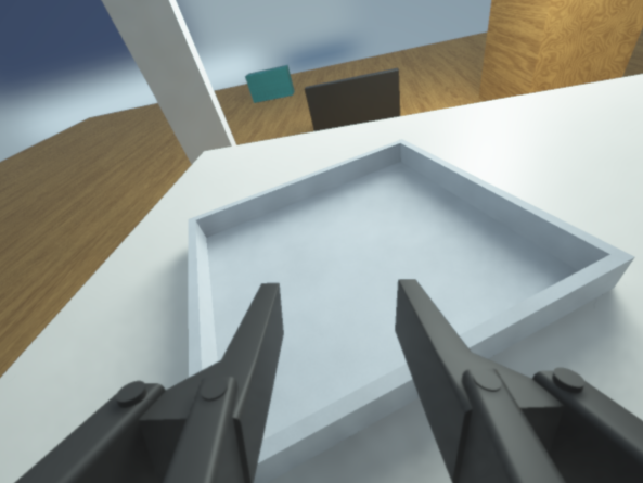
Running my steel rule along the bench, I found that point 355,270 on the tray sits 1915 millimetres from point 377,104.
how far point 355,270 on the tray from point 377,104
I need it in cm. 191.5
